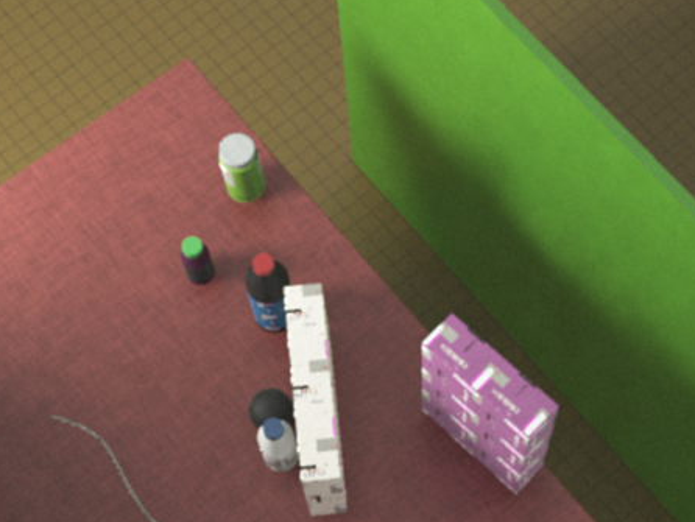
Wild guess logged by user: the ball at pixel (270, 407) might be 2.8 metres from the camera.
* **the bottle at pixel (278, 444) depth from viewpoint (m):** 2.12
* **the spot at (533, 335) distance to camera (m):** 2.99
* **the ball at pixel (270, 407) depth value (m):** 2.2
